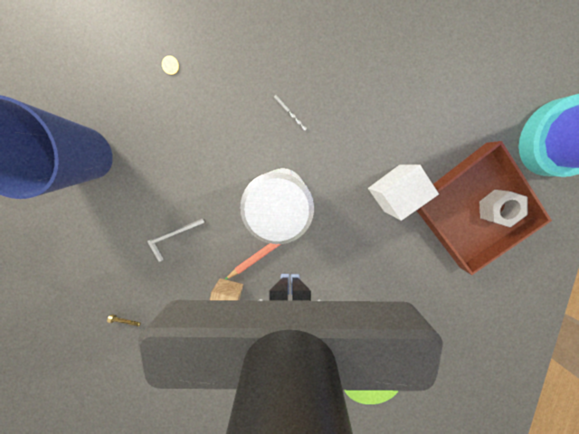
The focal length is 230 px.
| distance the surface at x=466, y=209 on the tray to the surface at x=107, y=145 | 46 centimetres. |
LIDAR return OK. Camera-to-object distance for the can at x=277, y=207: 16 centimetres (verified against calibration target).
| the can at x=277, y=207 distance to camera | 16 centimetres. |
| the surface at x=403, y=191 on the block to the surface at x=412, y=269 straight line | 13 centimetres. |
